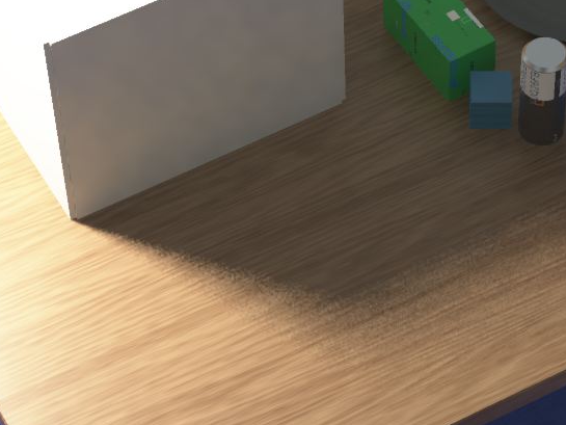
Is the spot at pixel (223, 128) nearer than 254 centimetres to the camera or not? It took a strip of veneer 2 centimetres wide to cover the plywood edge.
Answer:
No
